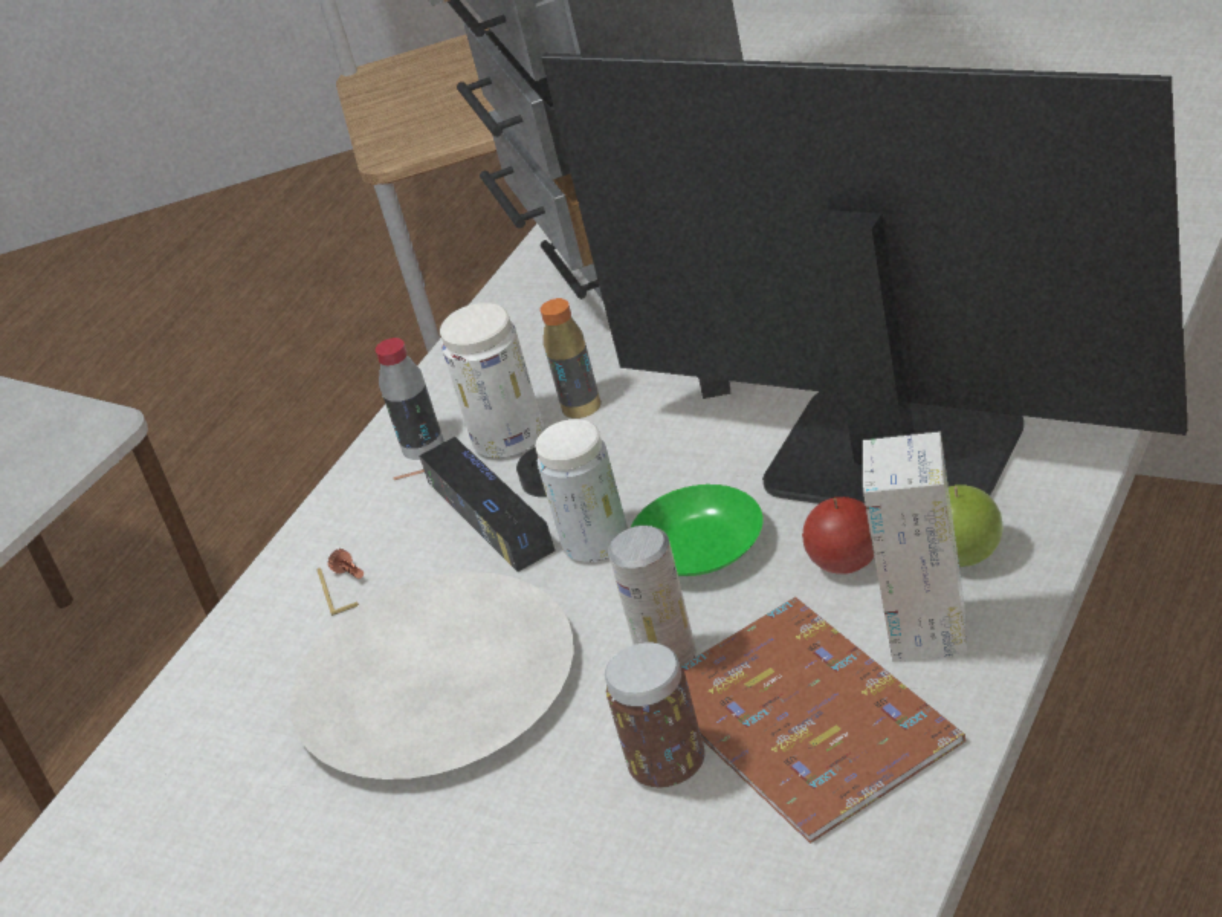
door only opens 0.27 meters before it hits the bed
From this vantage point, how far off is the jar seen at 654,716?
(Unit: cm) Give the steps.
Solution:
True size: about 6.4 cm
Opposite edges: (615, 725), (692, 705)
Size in pixels = sqrt((692 - 615)^2 + (725 - 705)^2) = 80 px
Focal length: about 2010 px
Depth = focal length * true size / size in pixels = 2010 * 6.4 / 80 = 160.8 cm
